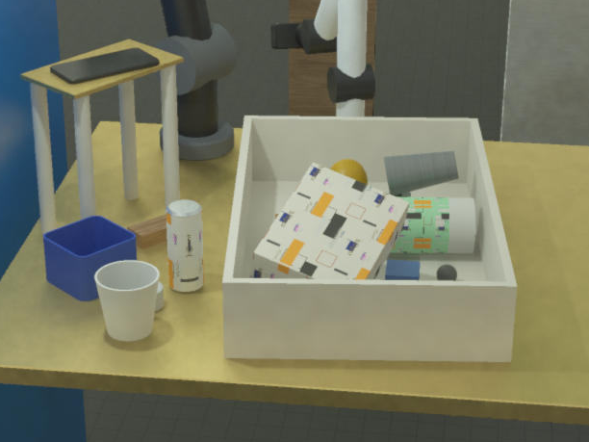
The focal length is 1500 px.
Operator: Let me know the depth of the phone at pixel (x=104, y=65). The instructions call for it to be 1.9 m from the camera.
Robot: I'd say 2.32 m.
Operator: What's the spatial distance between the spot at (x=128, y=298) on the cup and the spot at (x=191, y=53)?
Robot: Close to 0.66 m.
